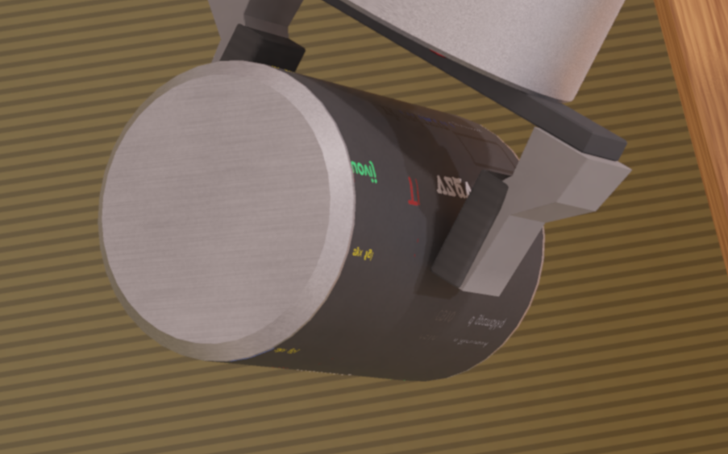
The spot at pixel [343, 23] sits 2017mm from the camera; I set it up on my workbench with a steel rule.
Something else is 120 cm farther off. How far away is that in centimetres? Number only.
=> 321.7
